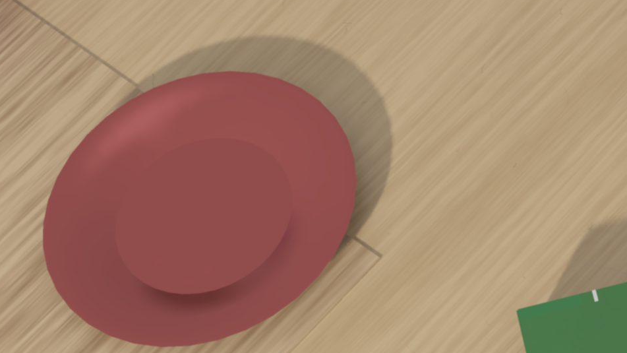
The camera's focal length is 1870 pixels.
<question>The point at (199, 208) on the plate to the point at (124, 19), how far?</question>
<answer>0.175m.</answer>
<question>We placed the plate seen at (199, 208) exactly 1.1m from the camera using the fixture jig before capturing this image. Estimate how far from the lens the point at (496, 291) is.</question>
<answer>1.023m.</answer>
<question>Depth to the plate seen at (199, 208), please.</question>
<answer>1.1m.</answer>
